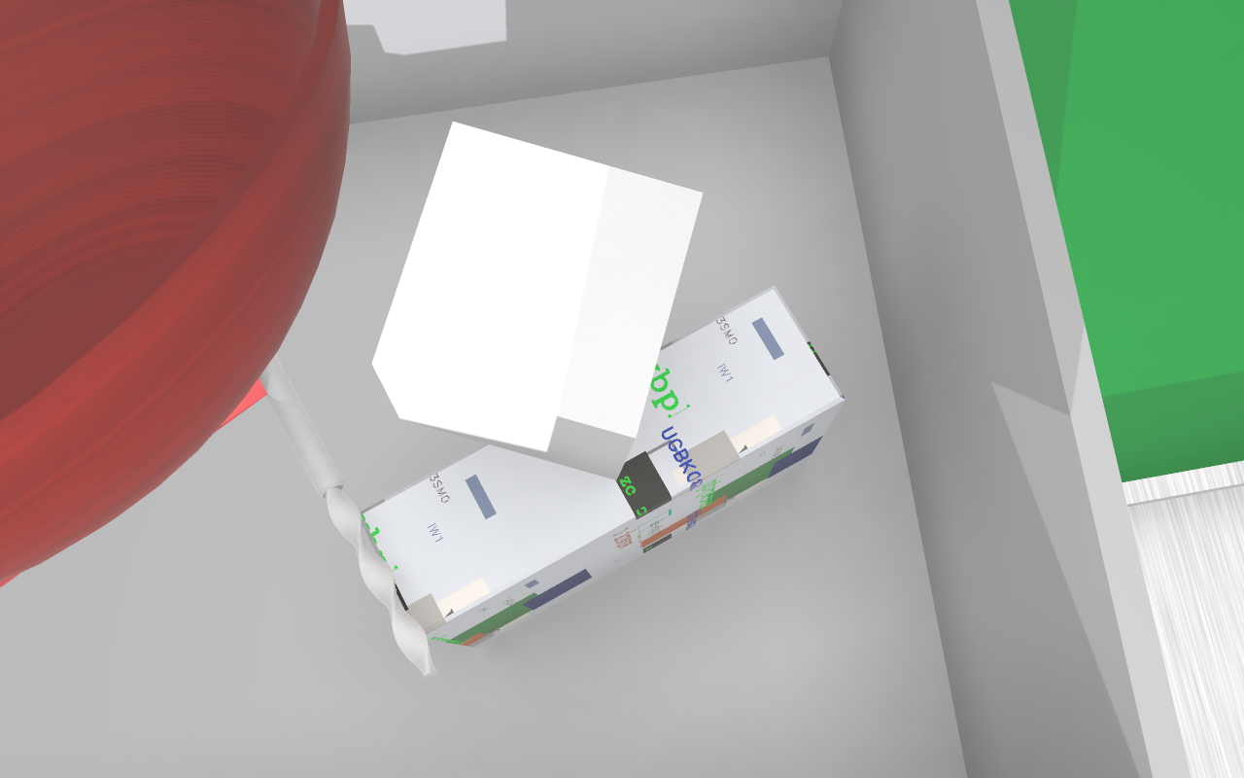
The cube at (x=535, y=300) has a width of 1.7 inches.
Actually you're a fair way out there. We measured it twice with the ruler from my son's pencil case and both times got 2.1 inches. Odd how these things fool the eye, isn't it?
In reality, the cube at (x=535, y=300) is 2.1 inches wide.
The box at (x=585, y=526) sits 11.2 inches from the camera.
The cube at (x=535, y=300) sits 9.5 inches from the camera.
